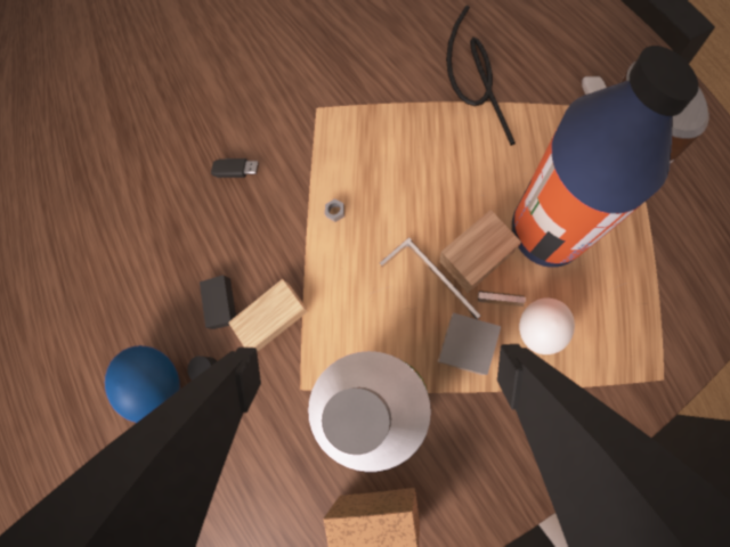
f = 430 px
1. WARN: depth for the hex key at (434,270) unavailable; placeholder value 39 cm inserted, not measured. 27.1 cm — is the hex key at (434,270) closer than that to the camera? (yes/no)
No.
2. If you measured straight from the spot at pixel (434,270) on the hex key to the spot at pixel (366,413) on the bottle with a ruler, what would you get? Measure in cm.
18.2 cm.
